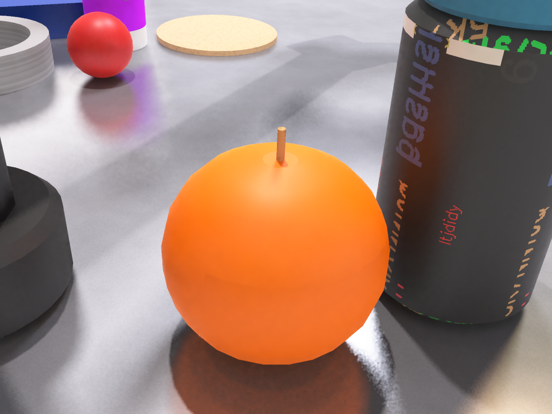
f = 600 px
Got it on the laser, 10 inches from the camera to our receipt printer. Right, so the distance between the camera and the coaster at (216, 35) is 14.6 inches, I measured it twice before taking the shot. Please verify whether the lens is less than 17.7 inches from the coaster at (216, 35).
Yes
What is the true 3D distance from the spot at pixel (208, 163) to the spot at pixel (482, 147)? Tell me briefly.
I get 2.5 inches.
